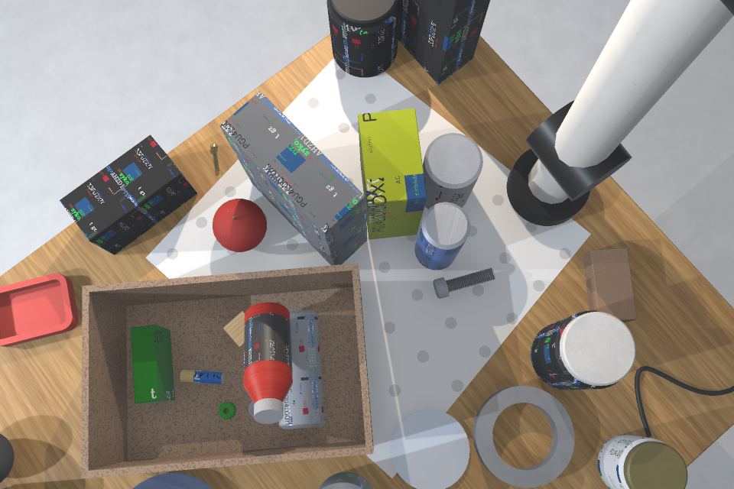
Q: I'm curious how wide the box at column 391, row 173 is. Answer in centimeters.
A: 6.5
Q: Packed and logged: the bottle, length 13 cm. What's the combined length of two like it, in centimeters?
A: 26
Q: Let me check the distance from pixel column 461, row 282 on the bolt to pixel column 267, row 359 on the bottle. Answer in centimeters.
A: 25.8
